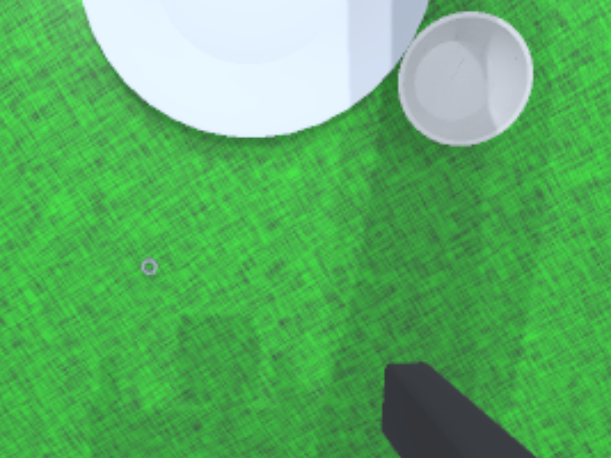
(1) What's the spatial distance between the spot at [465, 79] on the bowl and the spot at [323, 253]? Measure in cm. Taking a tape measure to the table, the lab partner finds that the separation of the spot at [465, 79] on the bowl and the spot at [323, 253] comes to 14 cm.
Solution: From what you told me, 14 cm.
